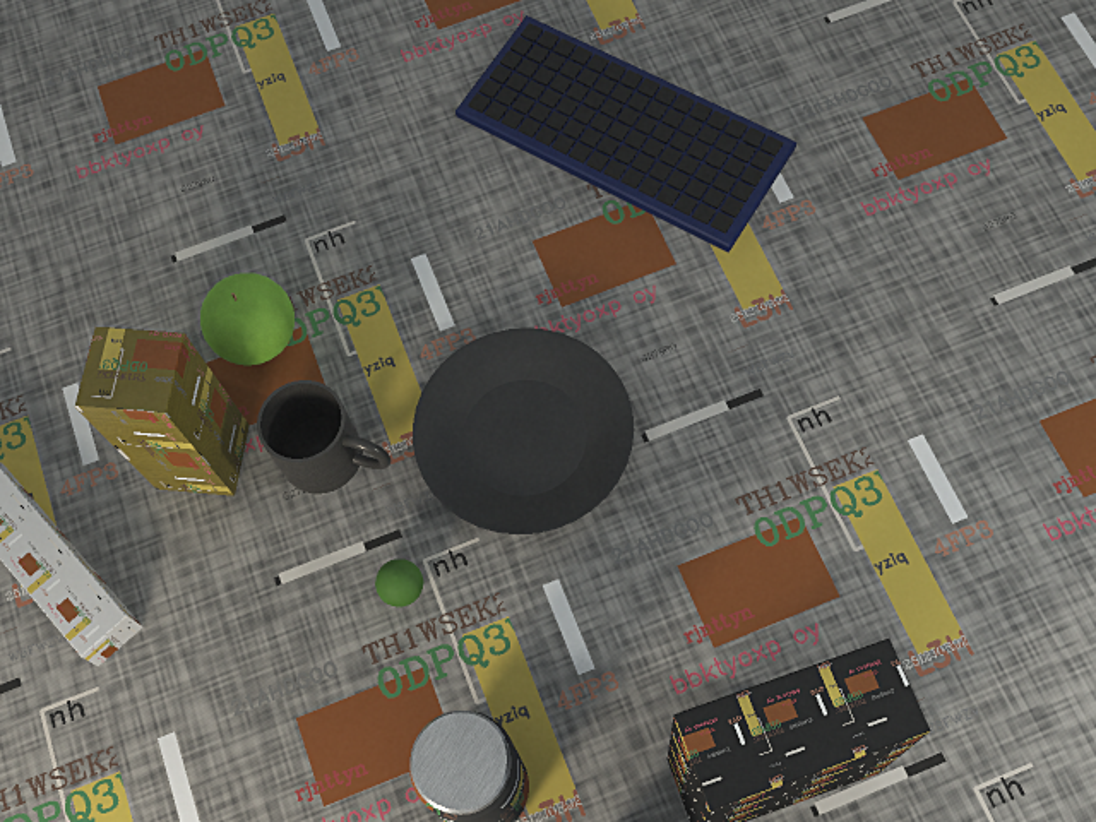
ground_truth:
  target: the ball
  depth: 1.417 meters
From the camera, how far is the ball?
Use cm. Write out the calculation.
Distance = 141.7 cm (your figure)
So the depth is 141.7 cm.
